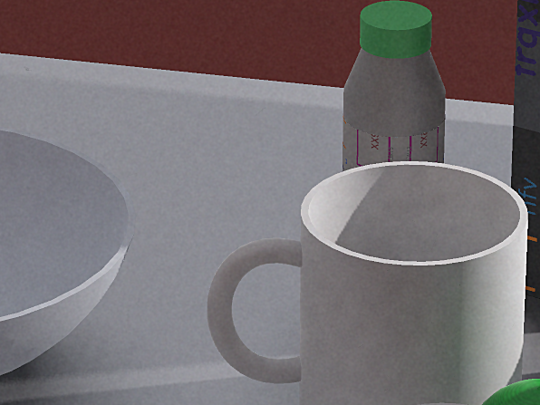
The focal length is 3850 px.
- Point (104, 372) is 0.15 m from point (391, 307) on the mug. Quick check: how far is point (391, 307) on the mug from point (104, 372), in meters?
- 0.15 m
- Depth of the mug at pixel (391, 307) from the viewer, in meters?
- About 1.42 m
